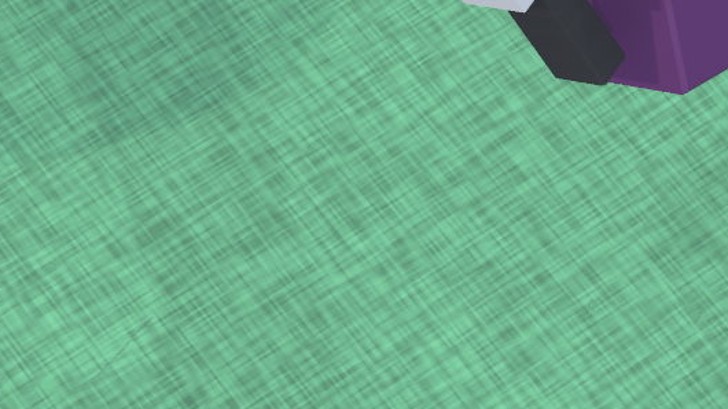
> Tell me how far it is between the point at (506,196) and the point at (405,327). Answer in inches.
2.1
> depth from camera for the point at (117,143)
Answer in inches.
42.6
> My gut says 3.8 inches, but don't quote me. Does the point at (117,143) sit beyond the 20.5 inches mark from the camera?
yes
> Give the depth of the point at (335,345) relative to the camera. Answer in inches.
41.3
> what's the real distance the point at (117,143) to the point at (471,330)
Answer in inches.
4.8
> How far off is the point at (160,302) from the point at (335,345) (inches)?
2.1
